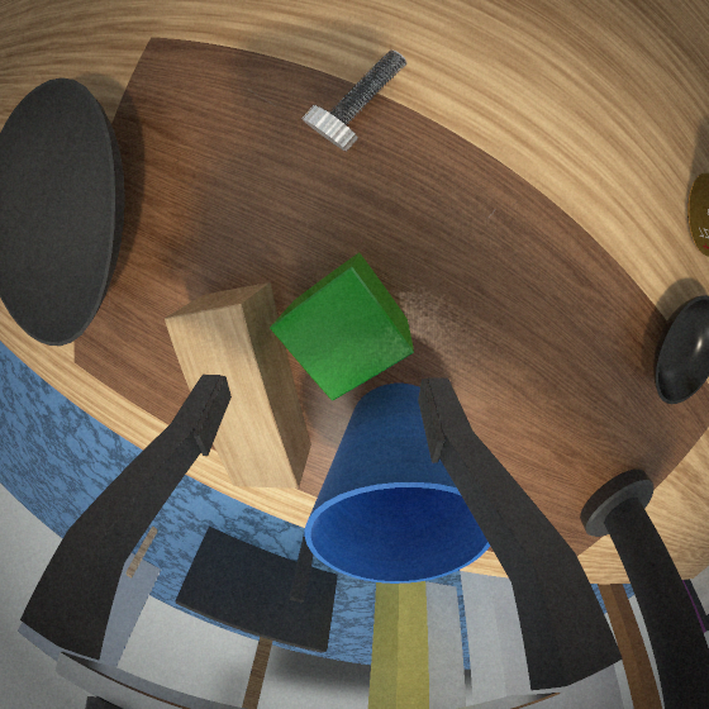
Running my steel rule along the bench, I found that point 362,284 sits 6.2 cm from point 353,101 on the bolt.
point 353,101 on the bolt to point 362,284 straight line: 6.2 cm
